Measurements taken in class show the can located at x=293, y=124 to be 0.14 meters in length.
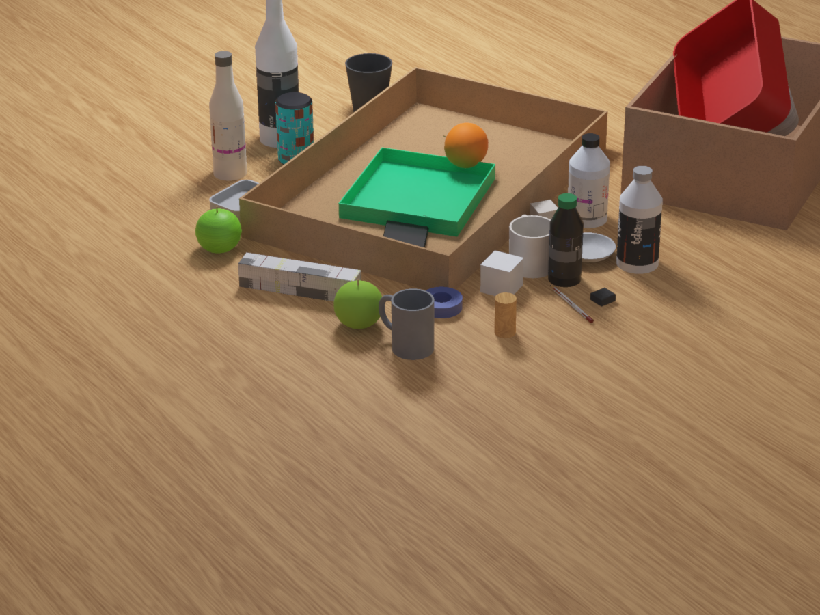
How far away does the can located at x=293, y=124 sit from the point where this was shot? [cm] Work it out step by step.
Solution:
True size = 14.0 cm (from the question)
Edge pixels: (293, 92), (296, 155)
Size in pixels = sqrt((296 - 293)^2 + (155 - 92)^2) = 63 px
Focal length ≈ 2010 px
Distance from the camera = focal length * true size / size in pixels = 2010 * 14.0 / 63 = 446.7 cm
